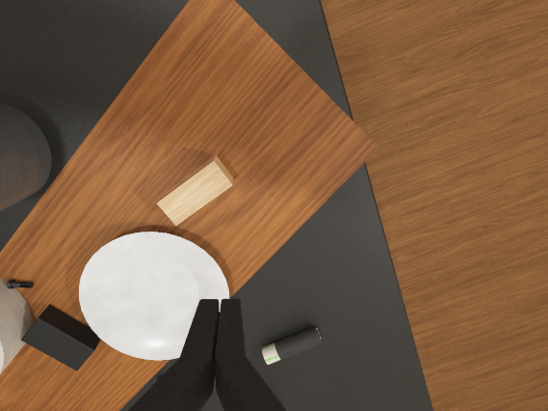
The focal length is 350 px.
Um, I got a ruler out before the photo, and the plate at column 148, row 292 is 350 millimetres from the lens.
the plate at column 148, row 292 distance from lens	350 millimetres
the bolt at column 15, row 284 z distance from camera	328 millimetres
